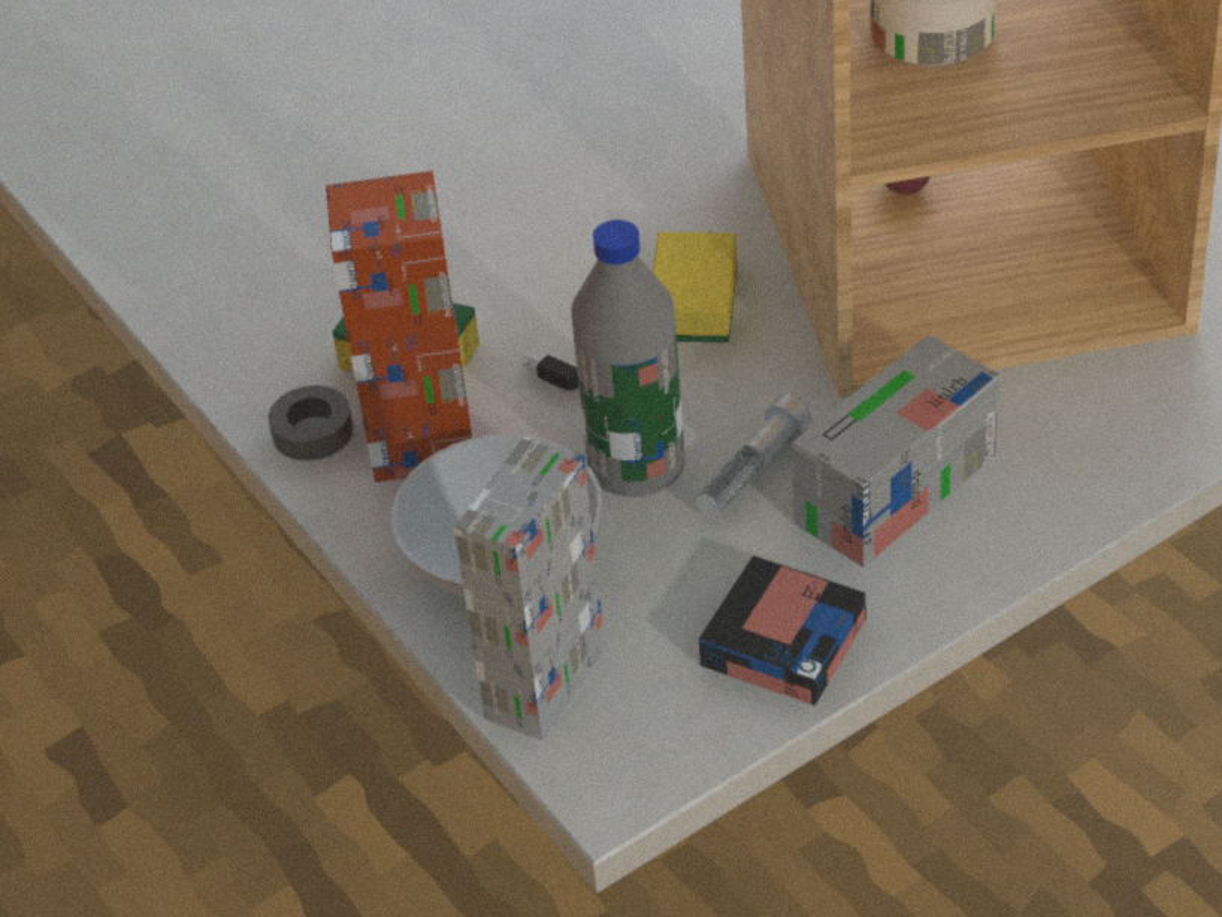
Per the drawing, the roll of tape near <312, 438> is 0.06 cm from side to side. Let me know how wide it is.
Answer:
About 0.06 m, going by the photo. Is 0.06 cm a typo?
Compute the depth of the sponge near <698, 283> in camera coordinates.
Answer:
About 1.86 m.
